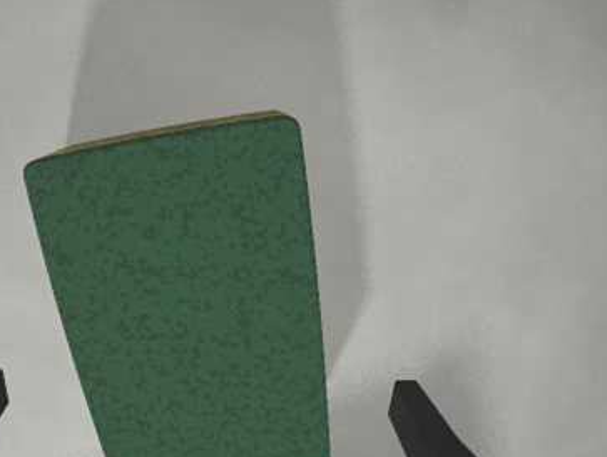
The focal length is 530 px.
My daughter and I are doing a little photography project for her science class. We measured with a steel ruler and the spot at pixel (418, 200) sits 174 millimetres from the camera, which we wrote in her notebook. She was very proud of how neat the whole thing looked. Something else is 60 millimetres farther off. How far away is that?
It works out to 234 millimetres.

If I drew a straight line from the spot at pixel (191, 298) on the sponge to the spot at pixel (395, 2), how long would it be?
Straight line: 110 millimetres.

